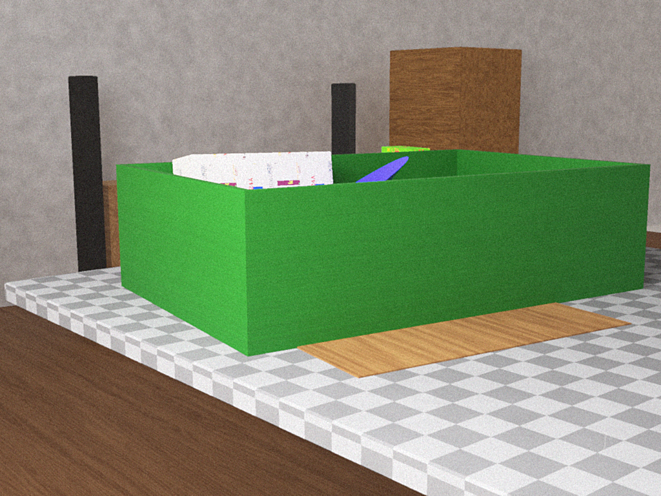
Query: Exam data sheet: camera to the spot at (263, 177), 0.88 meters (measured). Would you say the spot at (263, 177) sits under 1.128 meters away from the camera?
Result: Yes
